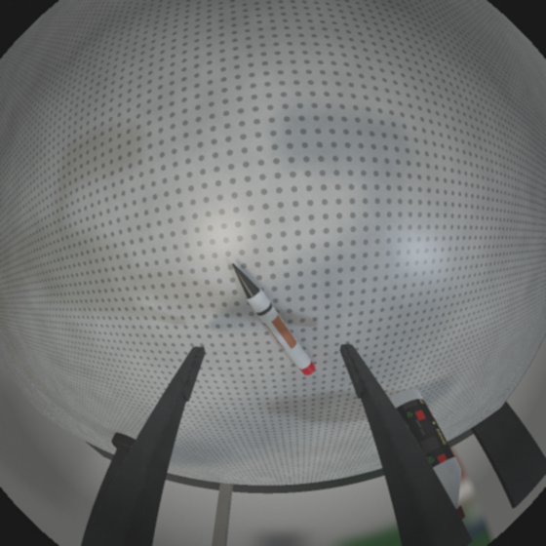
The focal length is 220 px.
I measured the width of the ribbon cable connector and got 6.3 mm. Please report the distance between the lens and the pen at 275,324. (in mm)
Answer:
128 mm.
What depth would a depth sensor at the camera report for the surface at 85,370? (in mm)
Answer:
172 mm.
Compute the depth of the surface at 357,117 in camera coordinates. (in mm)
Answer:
94 mm.
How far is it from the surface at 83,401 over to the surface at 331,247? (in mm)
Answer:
410 mm.
